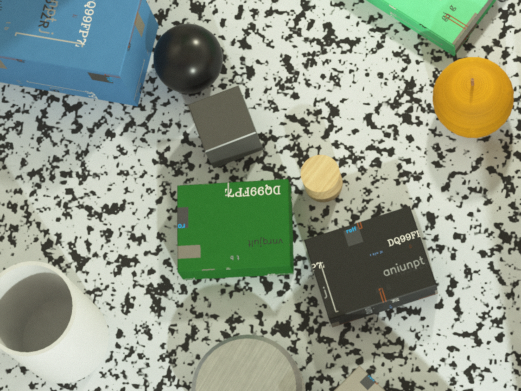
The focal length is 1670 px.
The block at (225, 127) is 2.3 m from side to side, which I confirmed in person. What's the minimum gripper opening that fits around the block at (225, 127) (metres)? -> About 0.04 m, going by the photo. Is 2.3 m a typo?
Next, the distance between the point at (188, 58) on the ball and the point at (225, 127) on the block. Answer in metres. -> approx. 0.06 m
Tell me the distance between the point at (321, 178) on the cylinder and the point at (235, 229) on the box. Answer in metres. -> approx. 0.08 m
